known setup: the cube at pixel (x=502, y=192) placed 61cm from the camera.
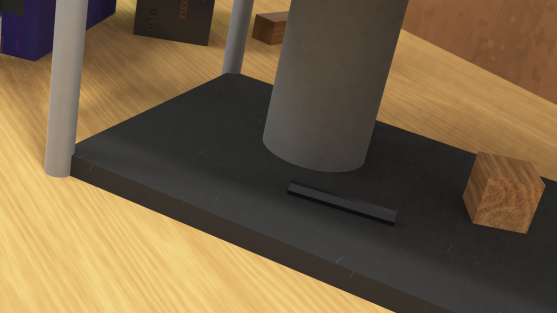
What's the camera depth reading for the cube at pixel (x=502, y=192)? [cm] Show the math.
Distance = 61.0 cm (your figure)
There's nothing to calculate: the depth is 61.0 cm.
